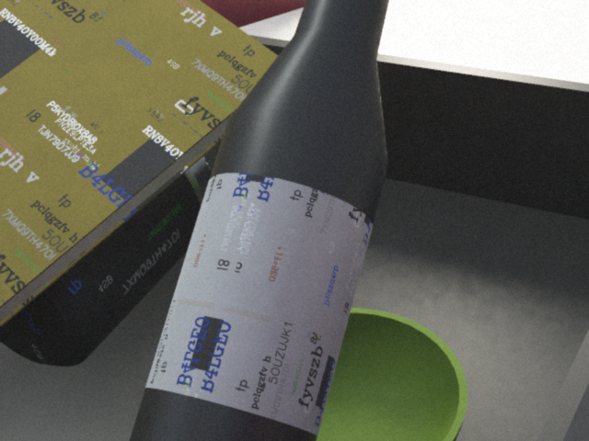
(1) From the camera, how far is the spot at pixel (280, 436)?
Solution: Somewhere near 32 centimeters.
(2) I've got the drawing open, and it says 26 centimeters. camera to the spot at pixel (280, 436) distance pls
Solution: 26 centimeters.
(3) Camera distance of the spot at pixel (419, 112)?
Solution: 42 centimeters from the camera.
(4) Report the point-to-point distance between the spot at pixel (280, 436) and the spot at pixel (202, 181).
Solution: 16 centimeters
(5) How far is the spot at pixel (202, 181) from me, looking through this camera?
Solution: Depth: 40 centimeters.
